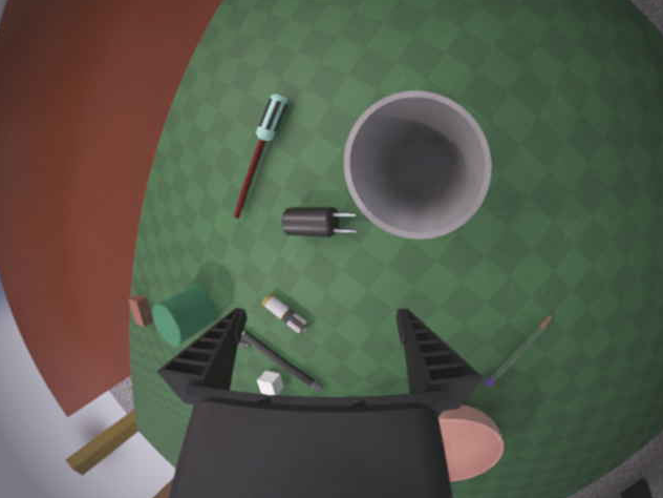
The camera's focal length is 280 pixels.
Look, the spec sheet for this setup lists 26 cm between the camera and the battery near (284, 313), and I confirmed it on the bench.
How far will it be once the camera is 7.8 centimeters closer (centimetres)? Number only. 18.2
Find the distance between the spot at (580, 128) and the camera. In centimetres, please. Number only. 13.5
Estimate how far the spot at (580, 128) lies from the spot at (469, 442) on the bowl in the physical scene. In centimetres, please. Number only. 31.7
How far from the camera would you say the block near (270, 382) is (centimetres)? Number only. 28.8
